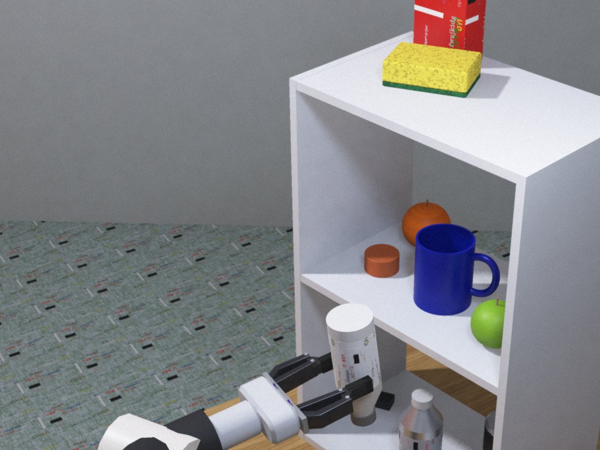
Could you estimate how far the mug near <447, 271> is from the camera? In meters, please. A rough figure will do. Around 1.5 meters.
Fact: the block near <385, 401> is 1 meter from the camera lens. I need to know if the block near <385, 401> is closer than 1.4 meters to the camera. Yep.
